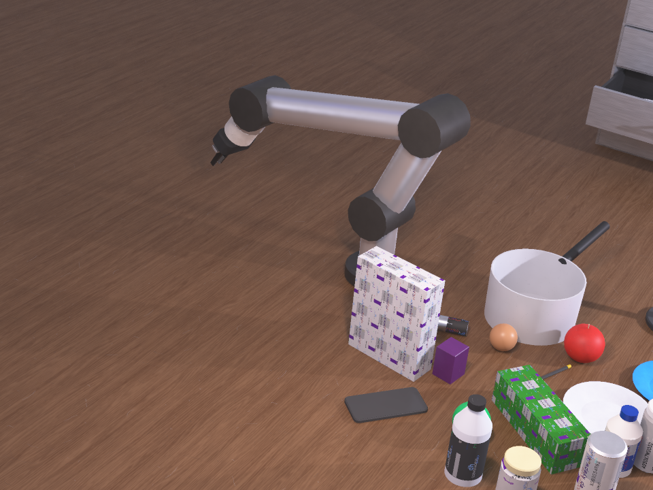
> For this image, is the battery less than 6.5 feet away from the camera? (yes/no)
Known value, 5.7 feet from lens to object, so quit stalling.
Yes.
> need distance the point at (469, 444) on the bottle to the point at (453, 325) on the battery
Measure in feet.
1.2
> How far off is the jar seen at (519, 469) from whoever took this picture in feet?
4.5
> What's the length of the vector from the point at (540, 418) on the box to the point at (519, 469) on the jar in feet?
0.5
